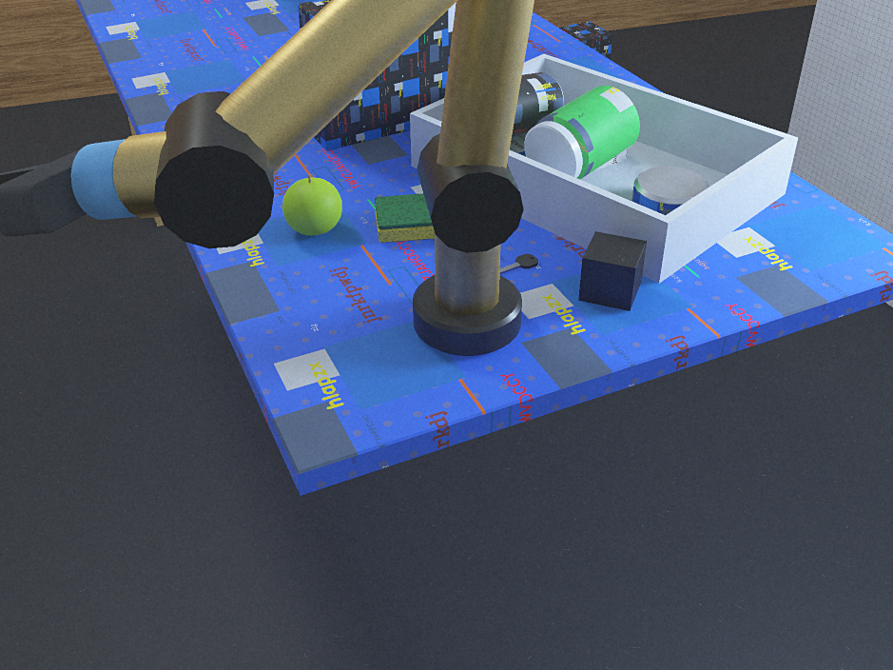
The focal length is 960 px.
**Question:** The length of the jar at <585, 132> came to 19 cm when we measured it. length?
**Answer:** 19 cm.

